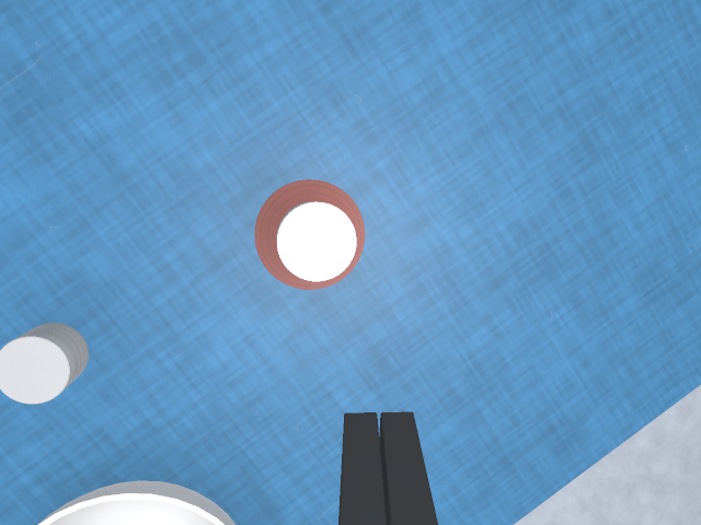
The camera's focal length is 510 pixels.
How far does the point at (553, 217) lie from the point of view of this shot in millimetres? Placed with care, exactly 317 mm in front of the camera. 317
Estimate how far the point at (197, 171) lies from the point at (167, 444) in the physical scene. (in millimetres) 160
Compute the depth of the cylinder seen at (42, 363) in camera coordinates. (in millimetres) 255
